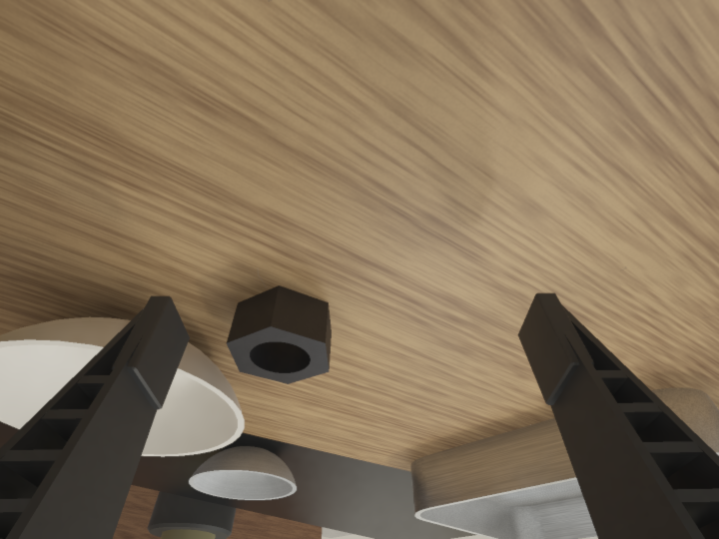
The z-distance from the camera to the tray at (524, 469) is 24 centimeters.
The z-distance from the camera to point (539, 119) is 11 centimeters.
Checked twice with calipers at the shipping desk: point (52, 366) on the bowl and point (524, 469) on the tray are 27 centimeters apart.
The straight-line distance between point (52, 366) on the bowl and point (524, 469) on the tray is 27 centimeters.
